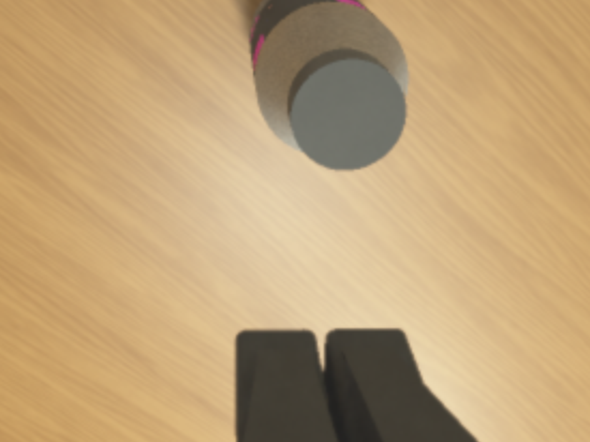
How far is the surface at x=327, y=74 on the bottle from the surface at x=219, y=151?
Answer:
124mm
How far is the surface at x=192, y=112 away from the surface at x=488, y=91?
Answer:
120mm
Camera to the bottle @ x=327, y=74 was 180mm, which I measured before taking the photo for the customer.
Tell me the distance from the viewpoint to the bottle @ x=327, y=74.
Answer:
180mm
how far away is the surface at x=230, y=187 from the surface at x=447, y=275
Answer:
105mm
